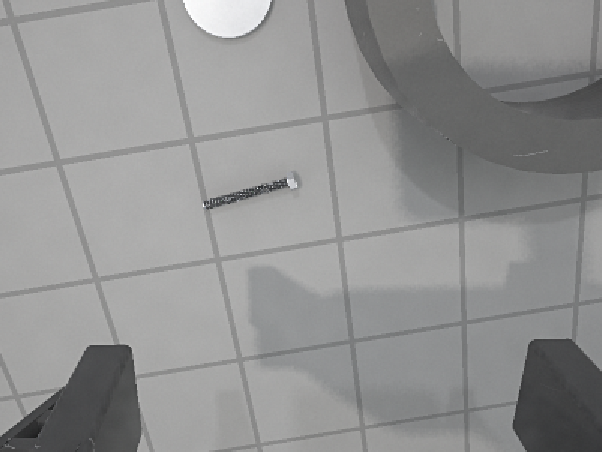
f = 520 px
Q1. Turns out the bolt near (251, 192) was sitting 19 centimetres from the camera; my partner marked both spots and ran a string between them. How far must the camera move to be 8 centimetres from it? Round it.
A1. 11 centimetres.

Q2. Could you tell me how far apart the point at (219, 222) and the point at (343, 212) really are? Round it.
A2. 5 centimetres.

